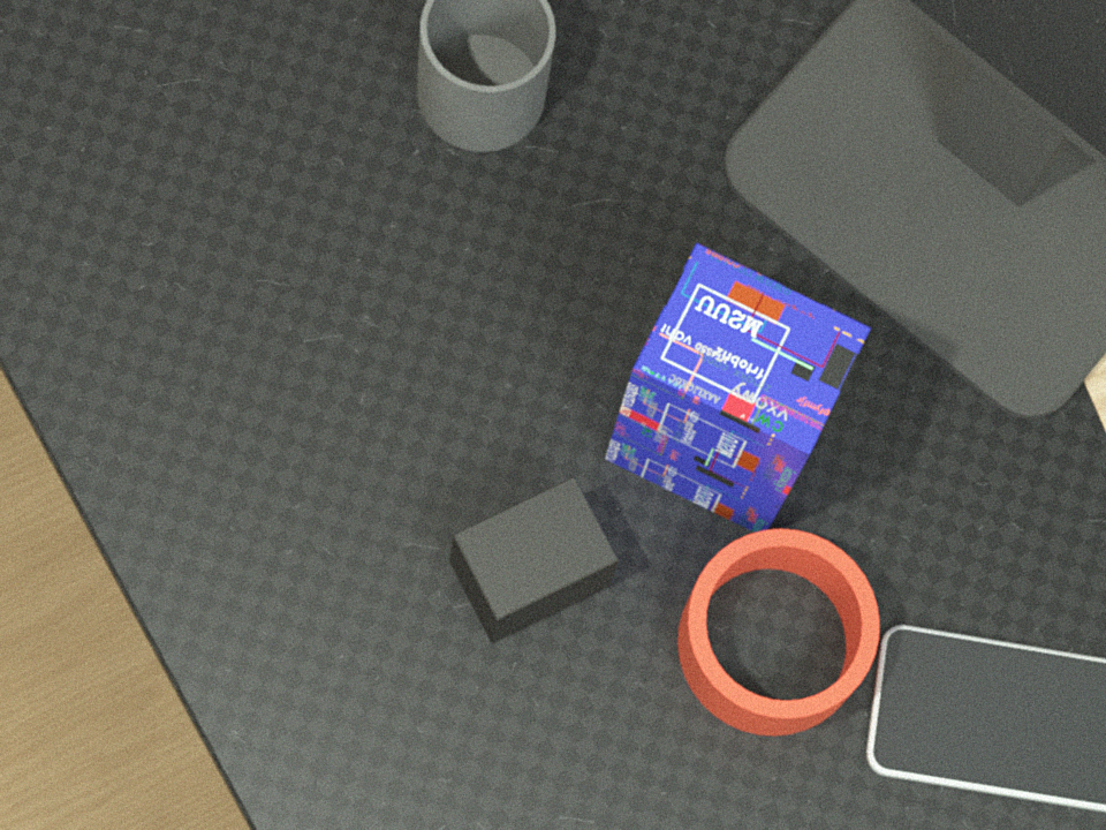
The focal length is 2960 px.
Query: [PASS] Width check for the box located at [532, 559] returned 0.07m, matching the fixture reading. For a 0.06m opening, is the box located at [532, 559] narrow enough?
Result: no
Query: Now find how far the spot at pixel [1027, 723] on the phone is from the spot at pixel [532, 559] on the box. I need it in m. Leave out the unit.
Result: 0.25
